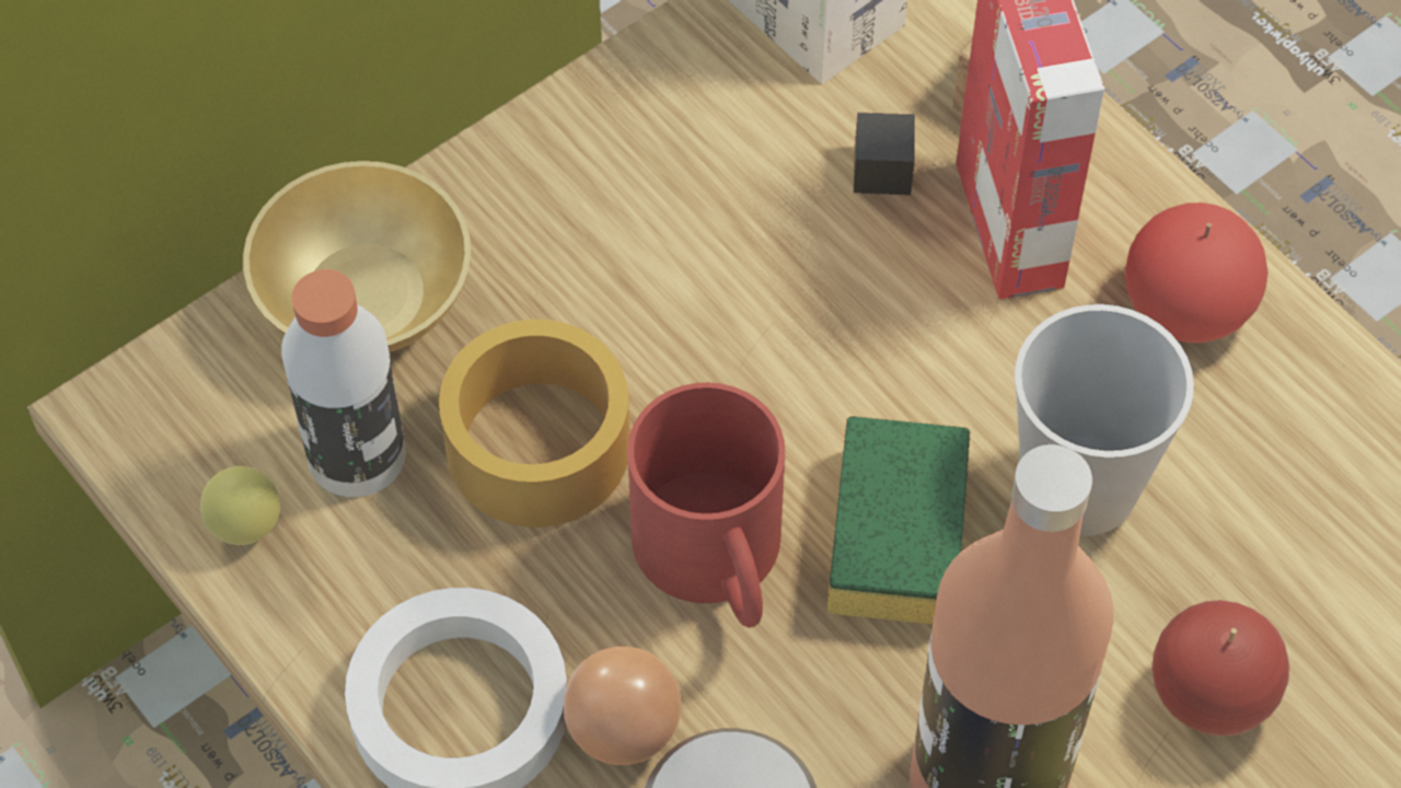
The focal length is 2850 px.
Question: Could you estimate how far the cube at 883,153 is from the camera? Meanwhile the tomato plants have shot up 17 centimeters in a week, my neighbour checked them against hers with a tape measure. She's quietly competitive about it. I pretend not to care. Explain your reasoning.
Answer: Real size ≈ 3.2 cm
Endpoints: (854, 152), (914, 154)
Apparent size = √((914 - 854)² + (154 - 152)²) = 60 px
Depth = focal length · real size / apparent size = 2850 · 3.2 / 60 = 152.0 cm
